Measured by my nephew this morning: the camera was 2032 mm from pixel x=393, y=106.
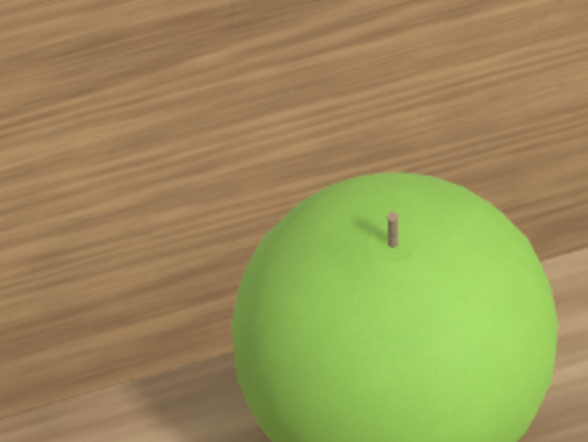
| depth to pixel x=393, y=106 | 2032 mm |
